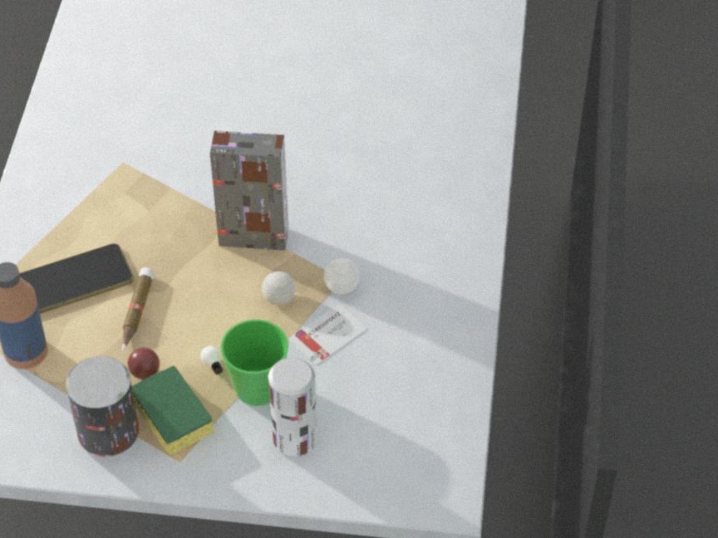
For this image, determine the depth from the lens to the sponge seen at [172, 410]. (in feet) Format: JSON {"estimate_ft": 7}
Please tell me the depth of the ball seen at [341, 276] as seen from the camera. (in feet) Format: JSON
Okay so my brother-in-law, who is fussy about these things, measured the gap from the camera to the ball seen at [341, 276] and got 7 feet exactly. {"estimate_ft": 7}
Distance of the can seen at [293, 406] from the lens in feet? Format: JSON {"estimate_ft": 6}
